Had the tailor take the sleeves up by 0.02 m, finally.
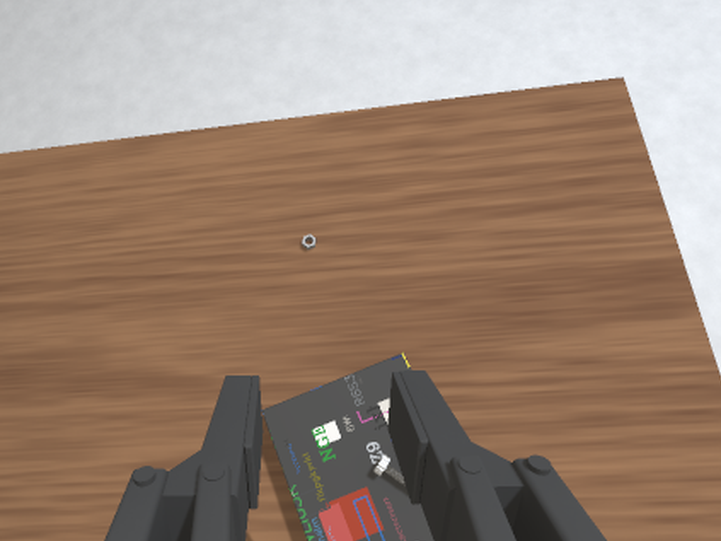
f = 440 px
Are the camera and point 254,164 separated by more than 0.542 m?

No.

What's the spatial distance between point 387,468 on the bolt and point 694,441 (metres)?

0.192 m.

